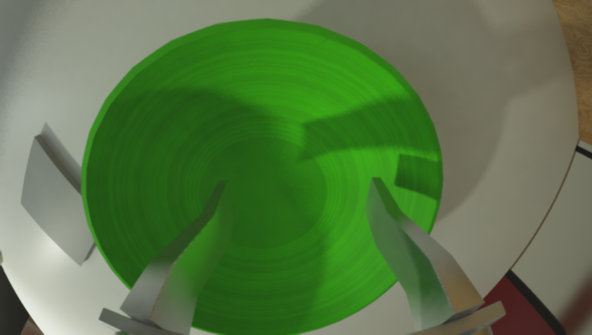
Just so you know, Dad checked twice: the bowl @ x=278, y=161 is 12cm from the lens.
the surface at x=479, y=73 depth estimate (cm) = 12.3
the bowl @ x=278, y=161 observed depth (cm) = 12
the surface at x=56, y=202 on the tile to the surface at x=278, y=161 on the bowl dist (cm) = 17.1
